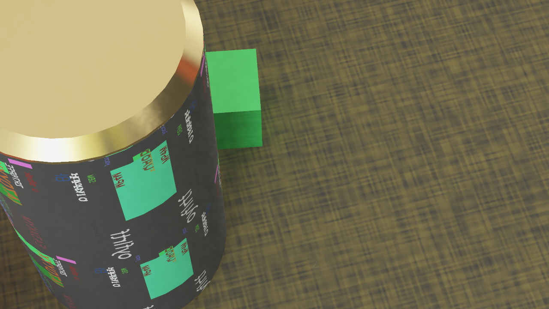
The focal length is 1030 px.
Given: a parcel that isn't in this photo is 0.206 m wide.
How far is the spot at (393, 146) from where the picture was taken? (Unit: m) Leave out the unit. 0.374
